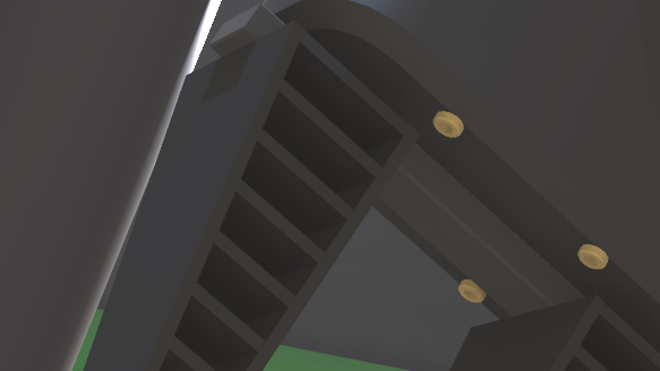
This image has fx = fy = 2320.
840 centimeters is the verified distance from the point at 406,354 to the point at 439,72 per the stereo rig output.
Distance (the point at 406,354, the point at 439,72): 840 centimeters
